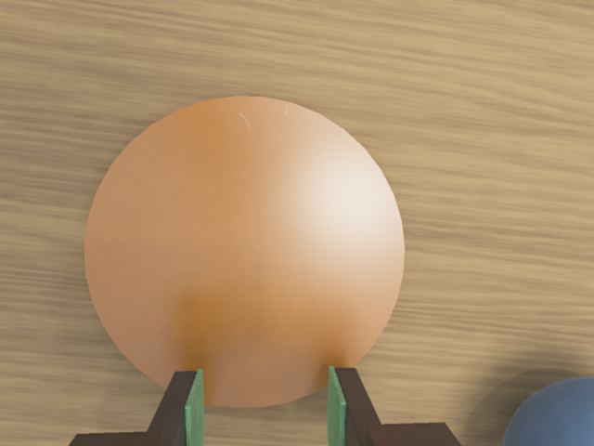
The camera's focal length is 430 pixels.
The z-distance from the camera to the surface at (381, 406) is 14 centimeters.
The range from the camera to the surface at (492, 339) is 14 centimeters.
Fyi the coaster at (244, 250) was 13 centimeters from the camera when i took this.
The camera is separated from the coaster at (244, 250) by 13 centimeters.
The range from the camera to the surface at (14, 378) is 13 centimeters.
